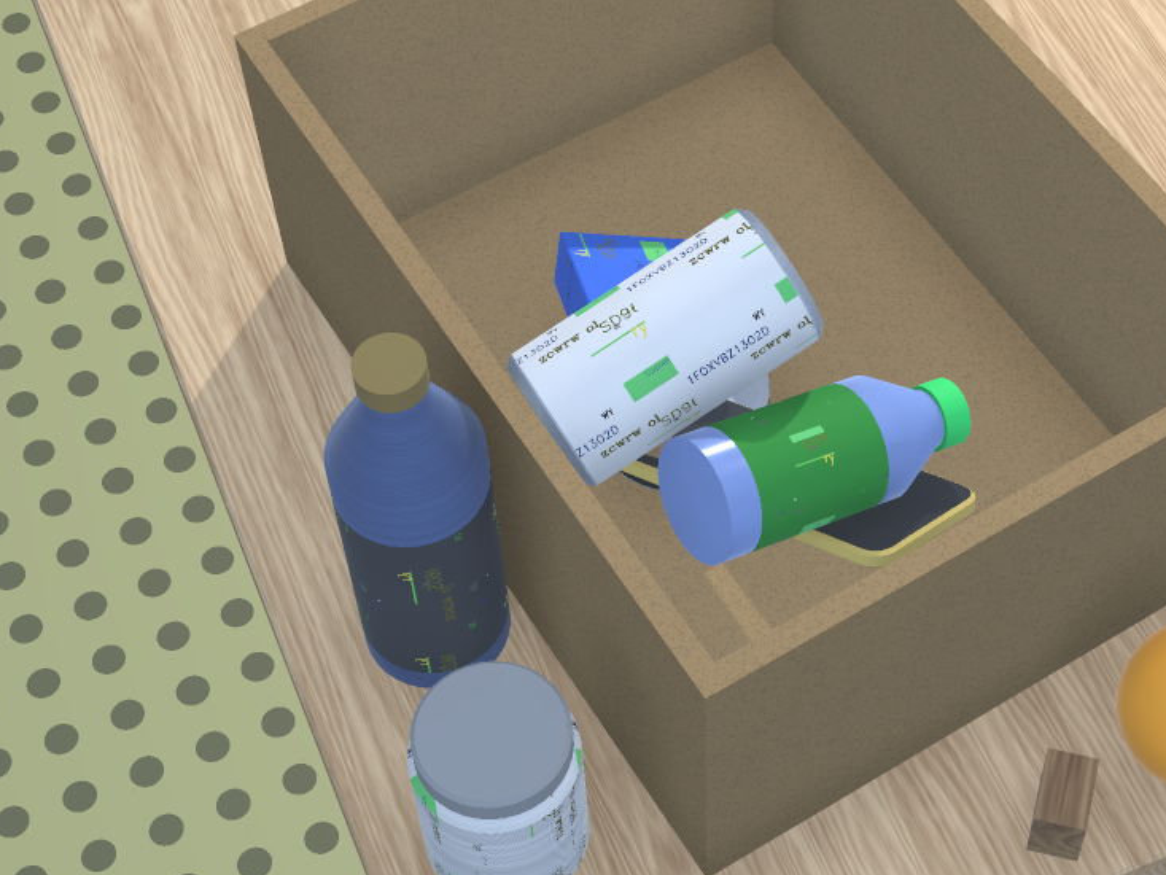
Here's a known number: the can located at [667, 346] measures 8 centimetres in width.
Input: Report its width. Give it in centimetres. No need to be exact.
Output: 8
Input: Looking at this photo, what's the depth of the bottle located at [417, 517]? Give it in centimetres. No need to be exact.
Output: 129
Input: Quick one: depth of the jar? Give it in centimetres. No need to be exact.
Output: 127
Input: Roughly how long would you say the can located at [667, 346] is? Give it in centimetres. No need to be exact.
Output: 15
